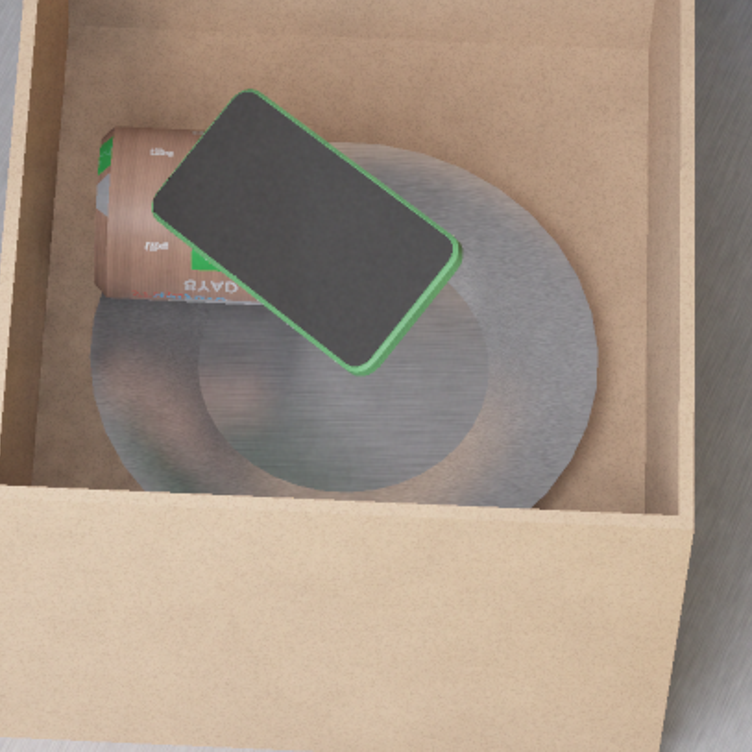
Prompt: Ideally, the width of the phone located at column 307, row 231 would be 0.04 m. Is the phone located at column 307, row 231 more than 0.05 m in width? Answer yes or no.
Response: Yes

